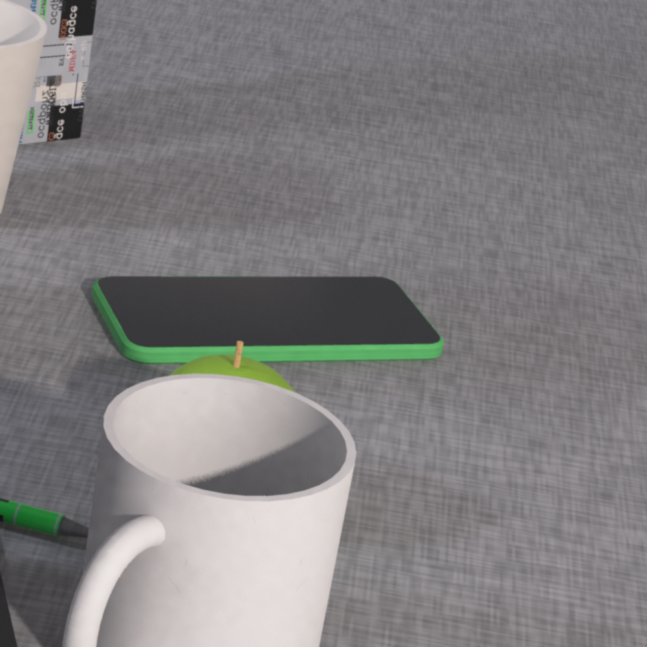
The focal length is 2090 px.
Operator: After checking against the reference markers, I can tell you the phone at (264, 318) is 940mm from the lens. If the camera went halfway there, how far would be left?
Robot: 470mm
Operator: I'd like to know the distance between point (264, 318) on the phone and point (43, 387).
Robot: 120mm
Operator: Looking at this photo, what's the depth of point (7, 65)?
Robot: 956mm
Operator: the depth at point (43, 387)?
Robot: 866mm
